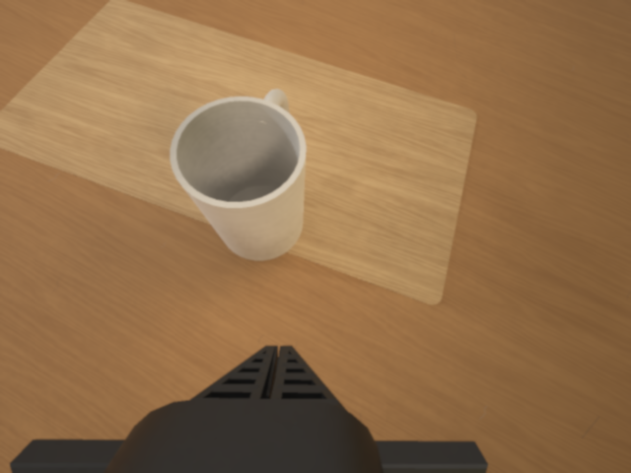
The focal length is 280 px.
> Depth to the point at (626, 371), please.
205 millimetres
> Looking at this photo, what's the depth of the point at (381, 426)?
184 millimetres
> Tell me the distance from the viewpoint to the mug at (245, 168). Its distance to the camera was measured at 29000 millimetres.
About 208 millimetres, going by the photo. Is 29000 millimetres a typo?
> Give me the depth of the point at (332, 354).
197 millimetres
